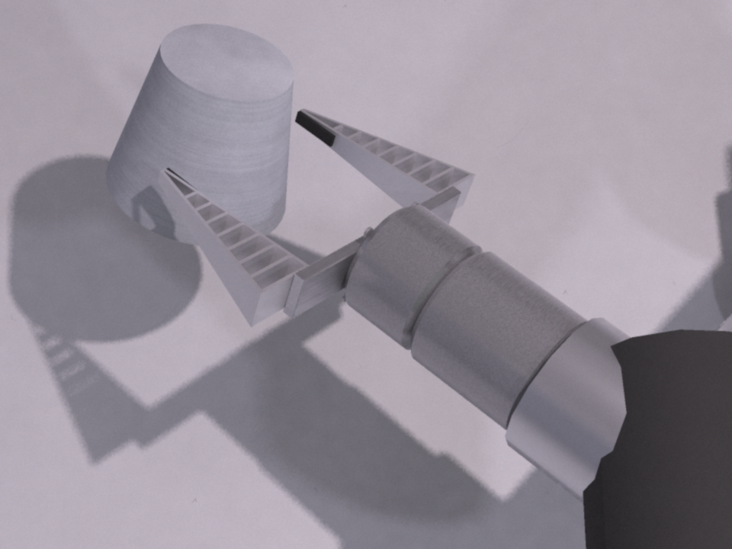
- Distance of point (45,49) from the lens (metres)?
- The camera sees point (45,49) at a depth of 0.92 meters.
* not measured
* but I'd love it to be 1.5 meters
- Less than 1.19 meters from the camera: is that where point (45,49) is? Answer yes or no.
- yes
